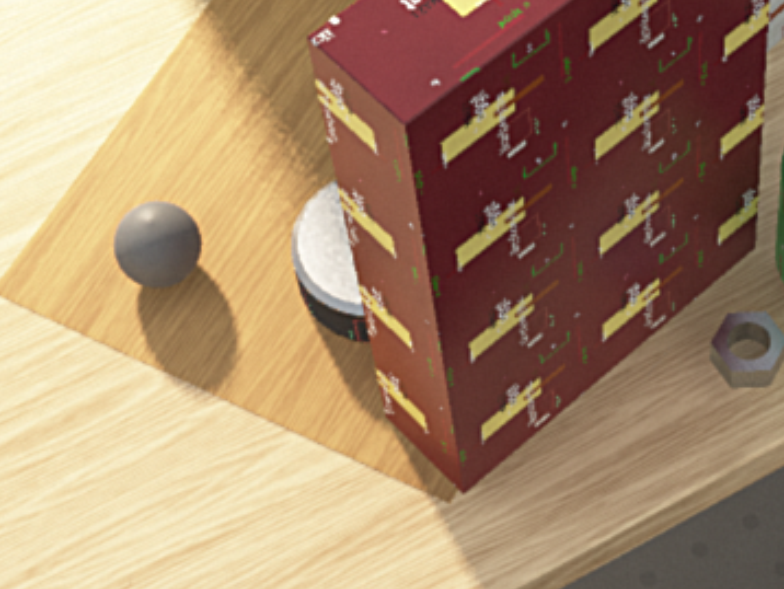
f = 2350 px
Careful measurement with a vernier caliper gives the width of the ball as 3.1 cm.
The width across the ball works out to 3.1 cm.
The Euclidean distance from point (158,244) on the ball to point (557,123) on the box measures 21.8 cm.
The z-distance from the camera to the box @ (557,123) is 71.1 cm.
